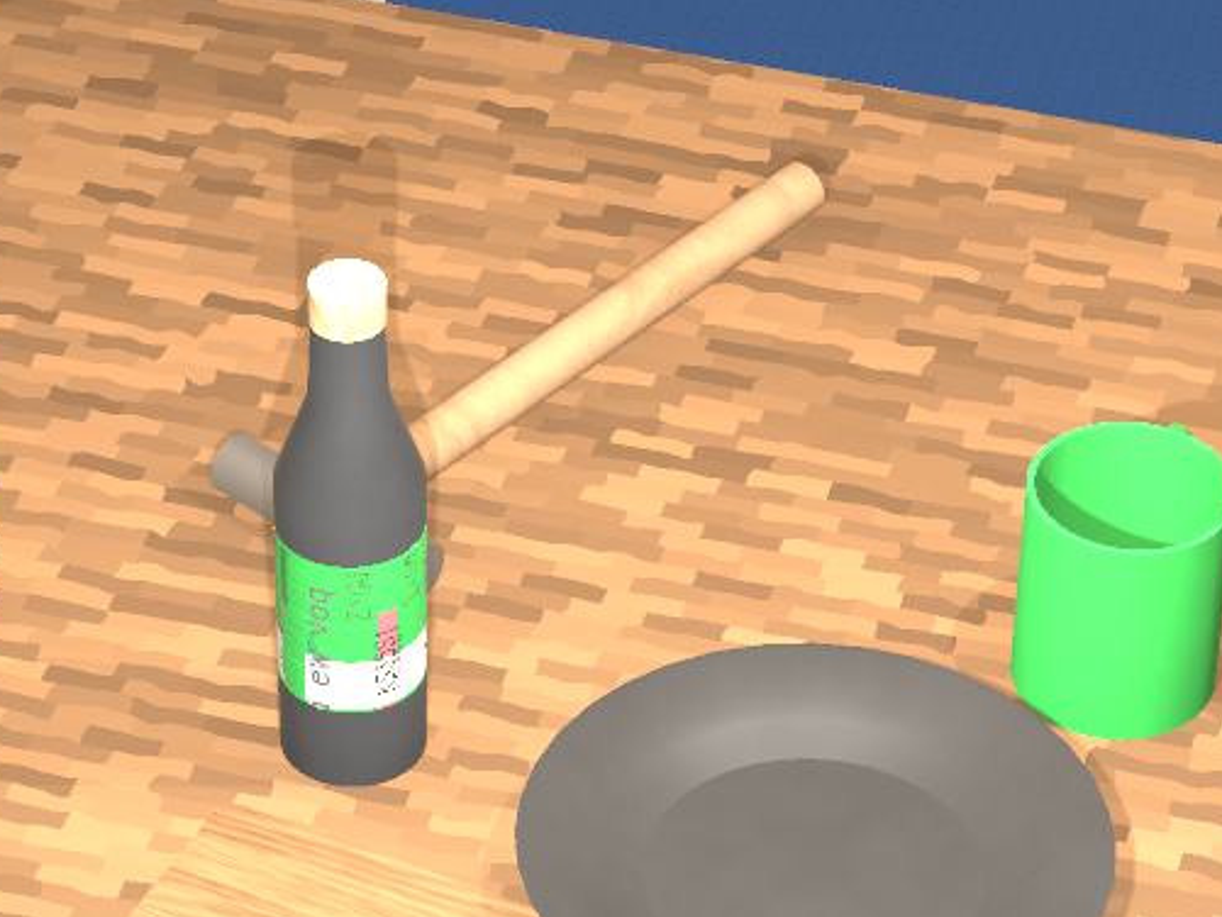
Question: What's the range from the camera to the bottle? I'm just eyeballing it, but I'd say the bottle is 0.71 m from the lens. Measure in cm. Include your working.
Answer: True span ≈ 5.9 cm
Endpoints: (274, 523), (425, 523)
Apparent span = 425 - 274 = 151 px
Focal length ≈ 5670 px
Depth = focal length · true span / apparent span = 5670 · 5.9 / 151 = 221.5 cm
